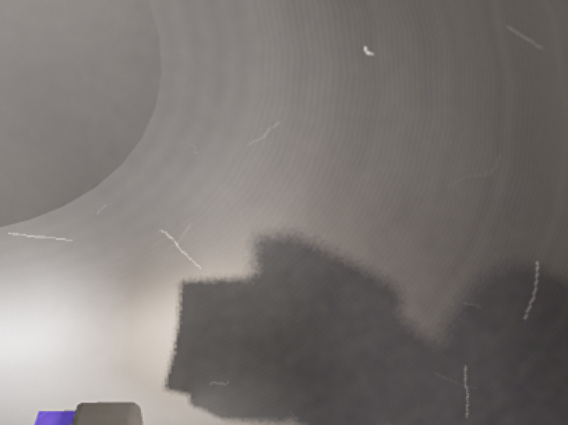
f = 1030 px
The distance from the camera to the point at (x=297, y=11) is 12.7 centimetres.
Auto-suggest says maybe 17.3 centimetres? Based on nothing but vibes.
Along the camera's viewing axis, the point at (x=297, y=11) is 12.7 centimetres out.
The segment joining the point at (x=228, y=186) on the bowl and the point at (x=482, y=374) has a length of 4.7 centimetres.
